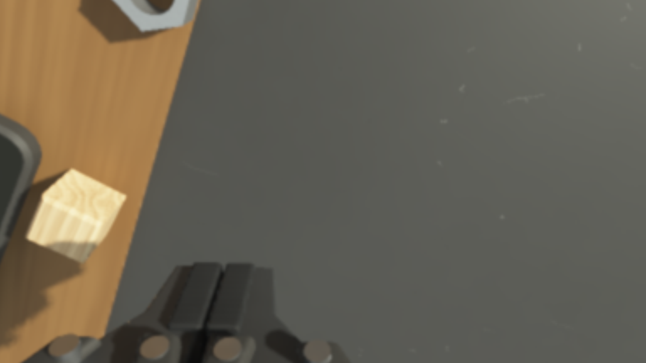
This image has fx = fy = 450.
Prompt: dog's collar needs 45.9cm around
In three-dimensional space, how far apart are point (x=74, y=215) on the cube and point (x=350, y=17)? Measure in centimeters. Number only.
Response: 10.3

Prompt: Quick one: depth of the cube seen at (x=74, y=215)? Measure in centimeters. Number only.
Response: 14

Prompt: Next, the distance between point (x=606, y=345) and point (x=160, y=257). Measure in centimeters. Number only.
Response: 19

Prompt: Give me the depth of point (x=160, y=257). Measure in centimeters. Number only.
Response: 17.5

